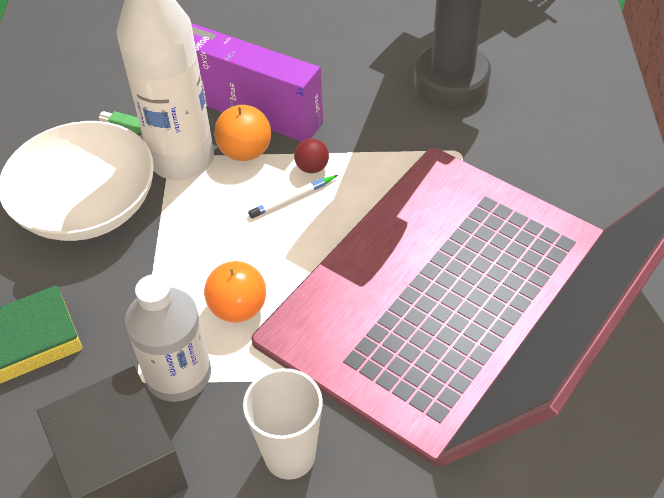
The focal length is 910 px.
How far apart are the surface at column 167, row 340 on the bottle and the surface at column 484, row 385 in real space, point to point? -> 29.8 cm
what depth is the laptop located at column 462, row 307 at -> 91.3 cm
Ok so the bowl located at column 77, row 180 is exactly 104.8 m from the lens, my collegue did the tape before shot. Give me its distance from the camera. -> 104.8 m can't be right. It looks like about 104.8 cm.
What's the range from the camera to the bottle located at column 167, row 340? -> 79.3 cm
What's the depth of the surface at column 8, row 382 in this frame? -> 88.8 cm
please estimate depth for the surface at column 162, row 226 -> 100.7 cm
